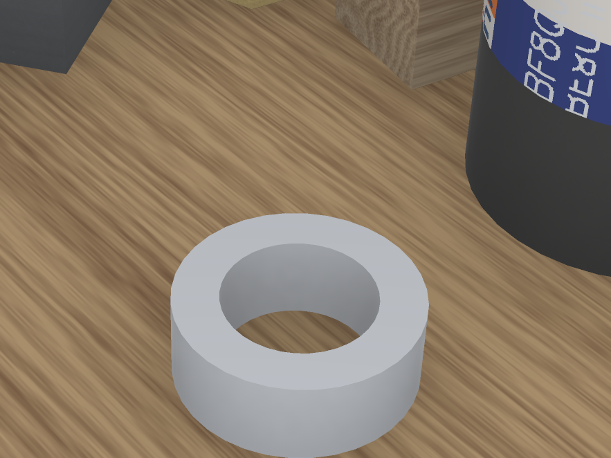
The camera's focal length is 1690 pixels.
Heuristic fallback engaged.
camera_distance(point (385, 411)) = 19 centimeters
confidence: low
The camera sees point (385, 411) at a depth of 33 centimeters.
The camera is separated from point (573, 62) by 34 centimeters.
